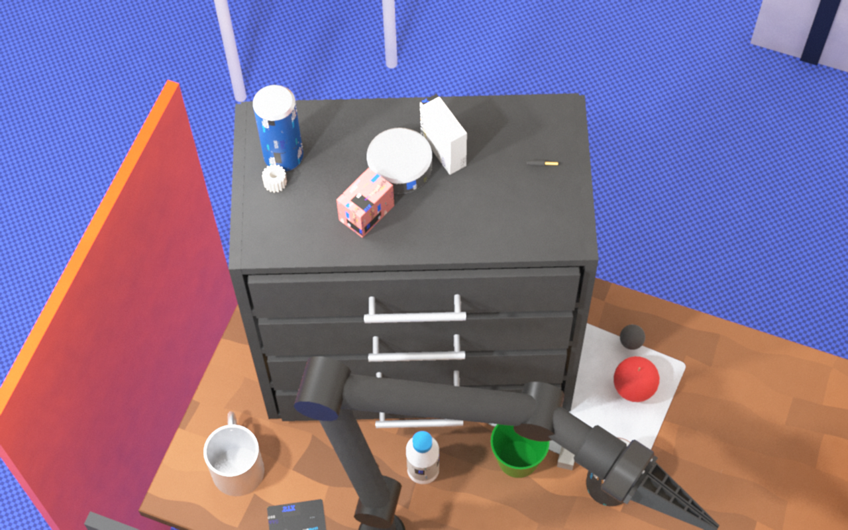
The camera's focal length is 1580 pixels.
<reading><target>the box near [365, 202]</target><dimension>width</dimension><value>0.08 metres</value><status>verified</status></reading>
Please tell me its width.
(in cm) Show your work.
Real size = 8.0 cm (as stated)
So the width is 8.0 cm.
